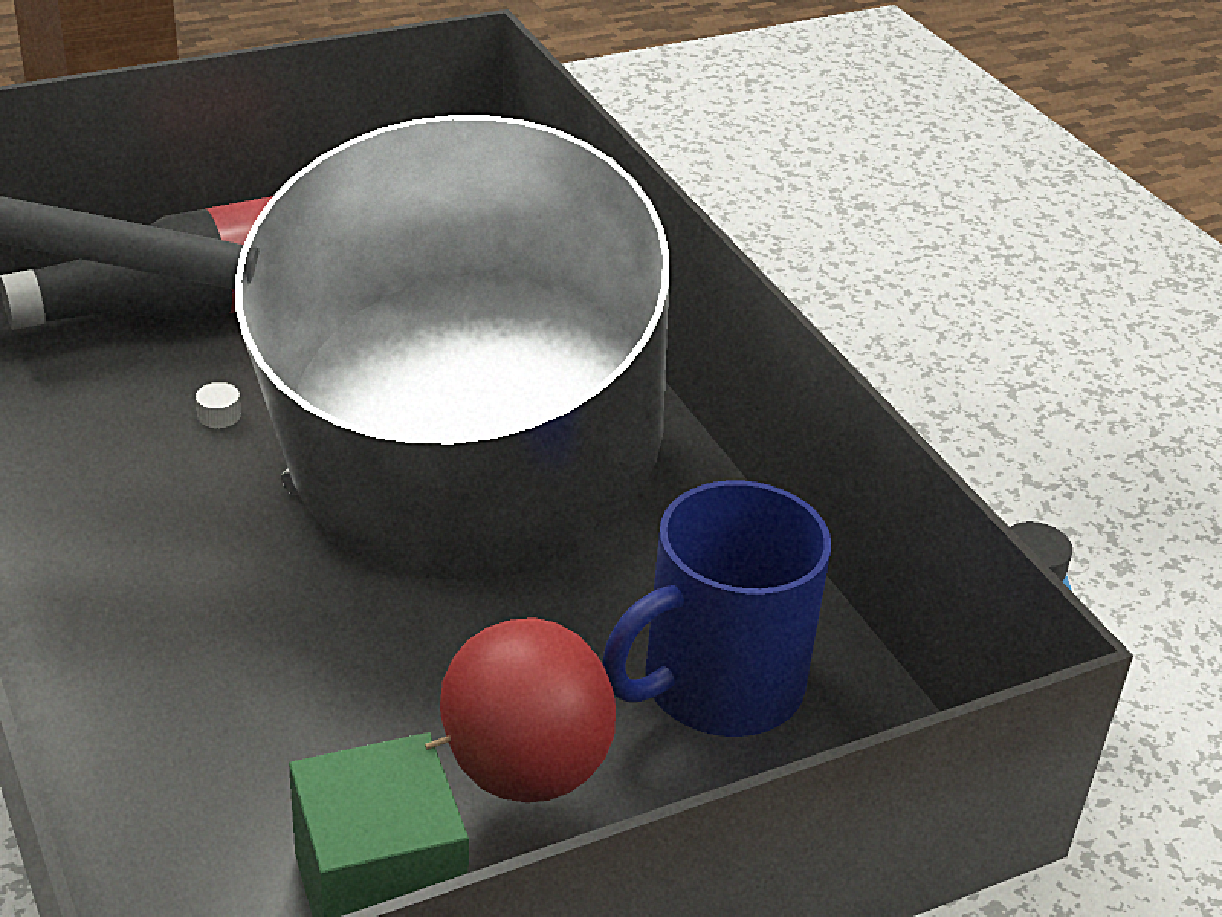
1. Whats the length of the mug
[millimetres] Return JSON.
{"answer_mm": 112}
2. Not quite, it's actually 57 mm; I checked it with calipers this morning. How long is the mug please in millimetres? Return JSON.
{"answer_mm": 57}
